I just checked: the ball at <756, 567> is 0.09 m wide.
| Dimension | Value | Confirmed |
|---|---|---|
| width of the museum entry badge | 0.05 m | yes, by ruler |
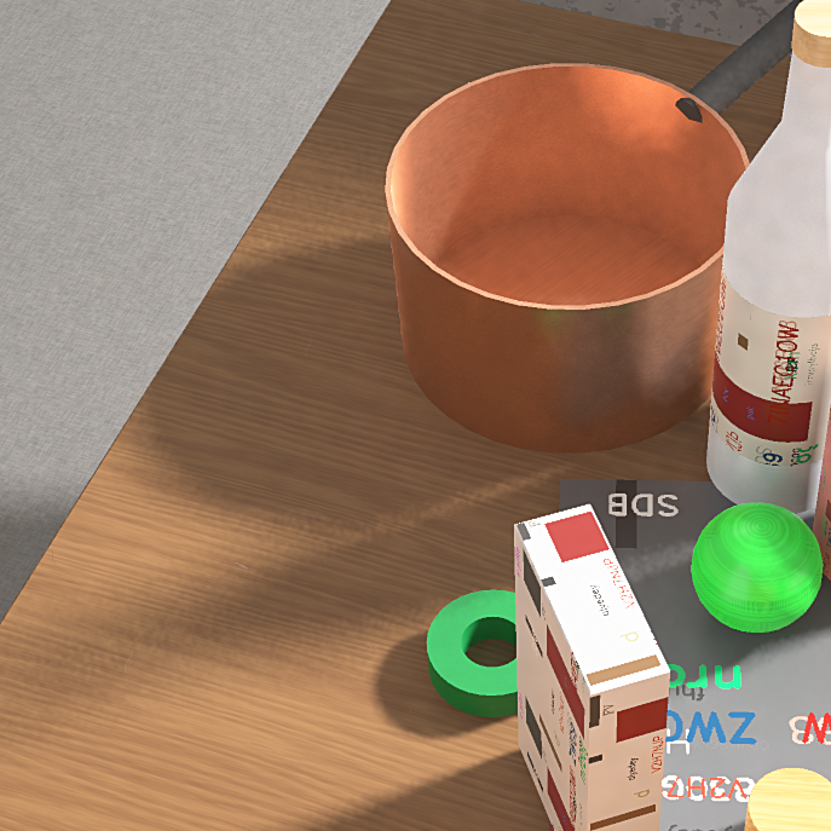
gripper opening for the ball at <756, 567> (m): 0.09
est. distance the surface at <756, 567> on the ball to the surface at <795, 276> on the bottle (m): 0.2
